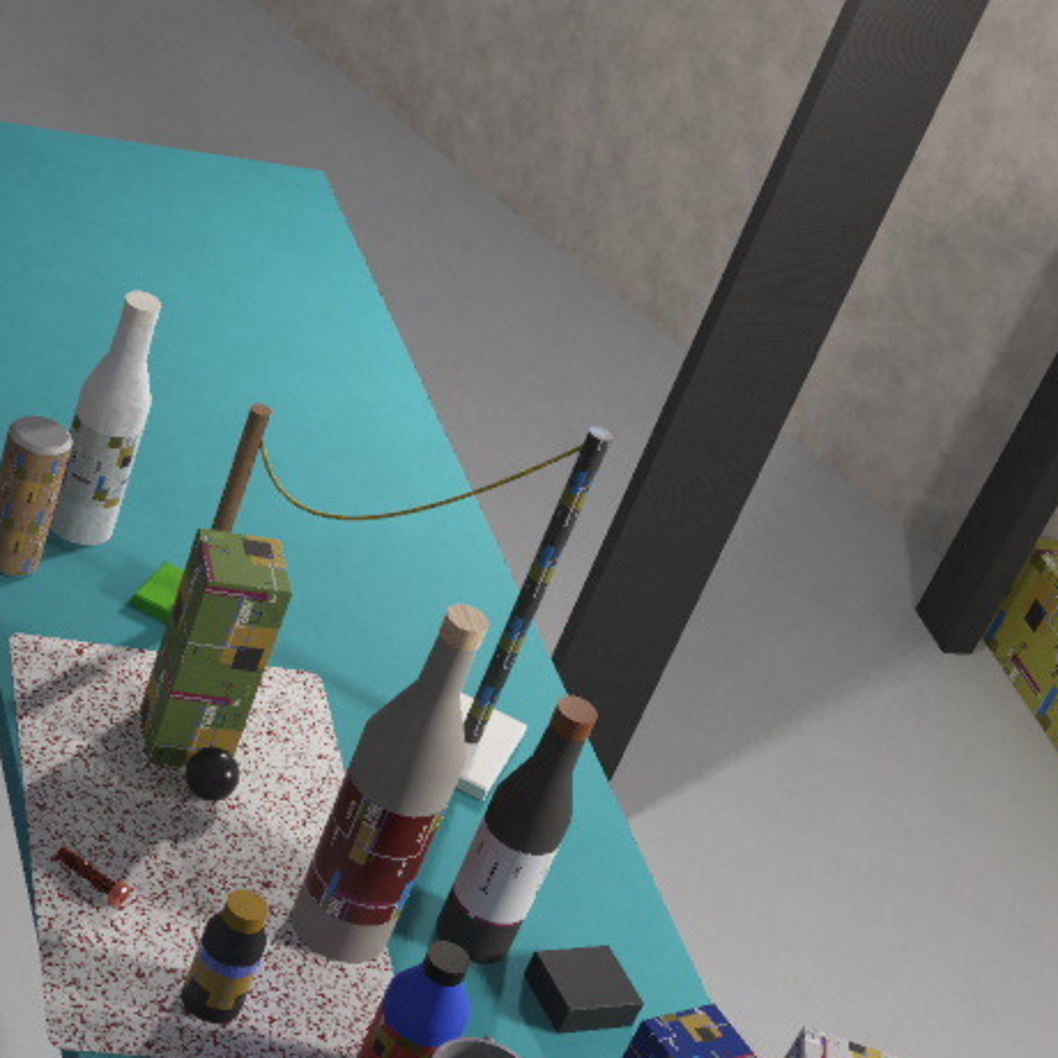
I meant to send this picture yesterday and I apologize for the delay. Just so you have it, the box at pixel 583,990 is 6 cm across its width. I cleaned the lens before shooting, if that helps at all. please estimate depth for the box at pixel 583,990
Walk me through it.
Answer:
Real size = 6.0 cm, as given
Edges: (536, 993), (630, 984)
Apparent size = sqrt((630 - 536)^2 + (993 - 984)^2) = 94 px
Focal length: about 2480 px
Distance = focal length * real size / apparent size = 2480 * 6.0 / 94 = 158.3 cm
